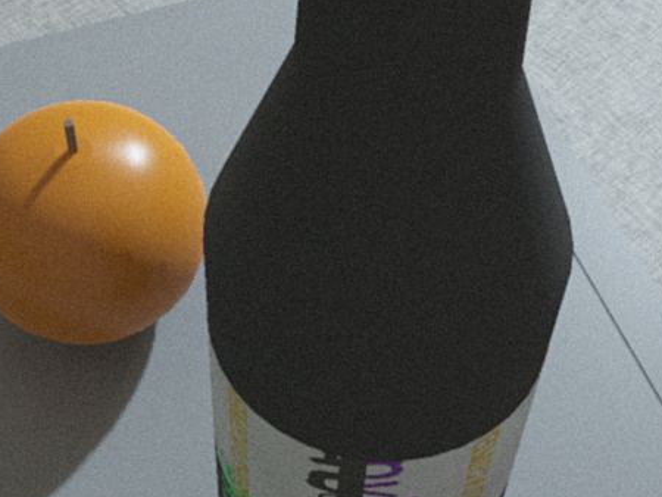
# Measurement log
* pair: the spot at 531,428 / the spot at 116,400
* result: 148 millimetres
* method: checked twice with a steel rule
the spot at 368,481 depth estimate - 327 millimetres.
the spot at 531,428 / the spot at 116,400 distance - 148 millimetres.
